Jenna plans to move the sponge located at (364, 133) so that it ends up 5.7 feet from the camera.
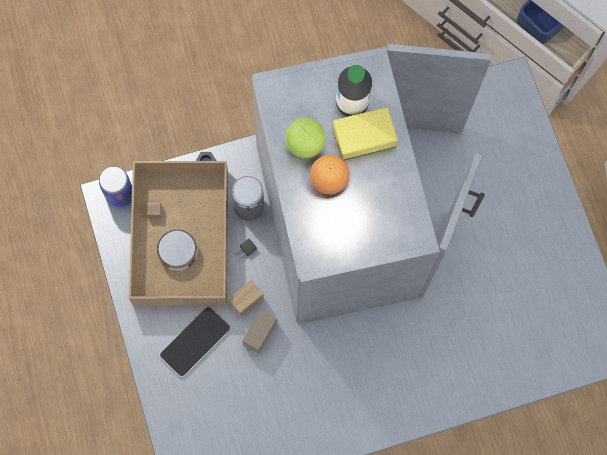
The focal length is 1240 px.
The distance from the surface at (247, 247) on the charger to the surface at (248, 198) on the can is 0.4 feet.
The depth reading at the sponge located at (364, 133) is 7.5 feet.
